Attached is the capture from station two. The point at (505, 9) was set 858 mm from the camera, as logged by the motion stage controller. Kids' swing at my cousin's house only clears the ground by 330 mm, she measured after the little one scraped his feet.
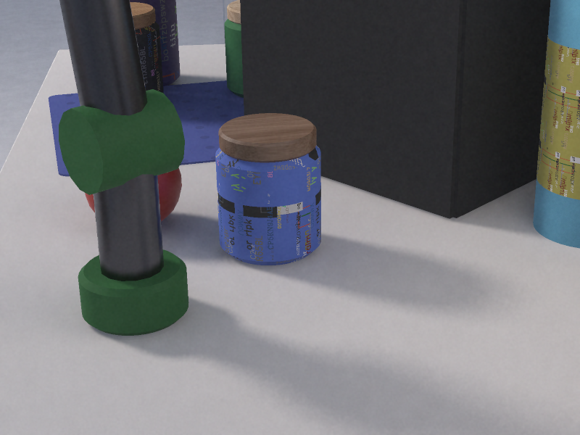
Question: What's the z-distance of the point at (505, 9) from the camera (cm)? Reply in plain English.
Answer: Using the given value, 85.8 cm.

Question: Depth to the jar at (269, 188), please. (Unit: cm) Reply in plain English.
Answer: It's 78.7 cm away.

